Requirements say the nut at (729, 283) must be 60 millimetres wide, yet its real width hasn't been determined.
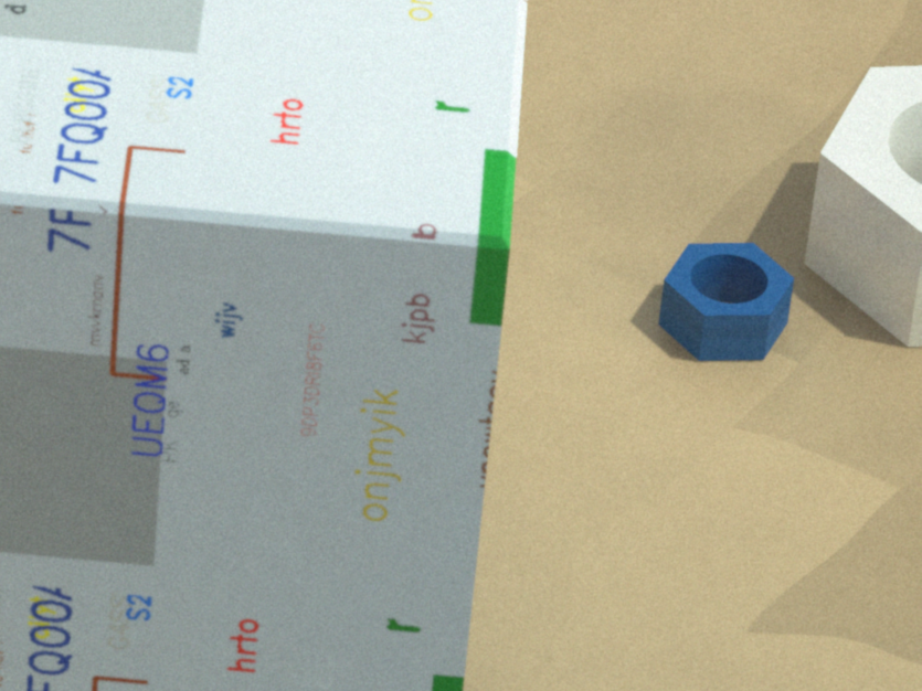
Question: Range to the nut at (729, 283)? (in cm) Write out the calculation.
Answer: Real size: about 1.8 cm
Edge pixels: (661, 301), (790, 301)
Size in pixels = 790 - 661 = 129 px
Focal length: about 6440 px
Distance = focal length * real size / size in pixels = 6440 * 1.8 / 129 = 89.9 cm
